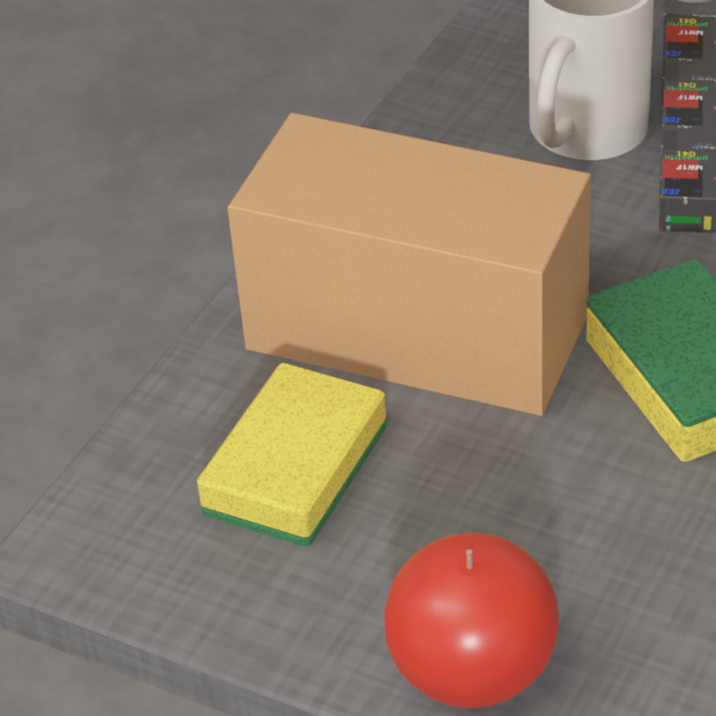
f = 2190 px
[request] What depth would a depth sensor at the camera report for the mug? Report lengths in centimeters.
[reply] 125 centimeters
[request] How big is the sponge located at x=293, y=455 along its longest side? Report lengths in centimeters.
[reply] 9 centimeters
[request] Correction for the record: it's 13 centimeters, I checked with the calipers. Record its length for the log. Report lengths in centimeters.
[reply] 13 centimeters
